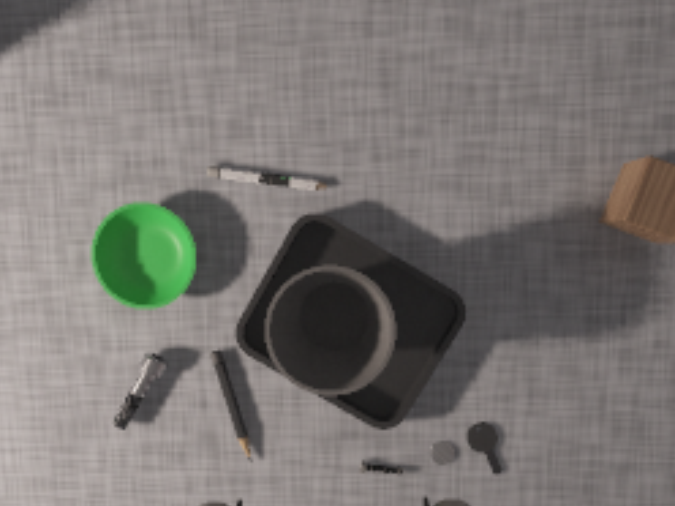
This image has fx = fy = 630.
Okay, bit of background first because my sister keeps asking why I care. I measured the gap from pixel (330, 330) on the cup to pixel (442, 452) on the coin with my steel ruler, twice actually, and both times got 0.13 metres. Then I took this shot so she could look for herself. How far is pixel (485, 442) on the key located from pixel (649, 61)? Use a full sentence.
A straight line from pixel (485, 442) on the key to pixel (649, 61) would be 0.301 metres long.
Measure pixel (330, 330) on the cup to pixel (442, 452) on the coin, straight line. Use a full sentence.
The vector from pixel (330, 330) on the cup to pixel (442, 452) on the coin has a length of 0.13 metres.
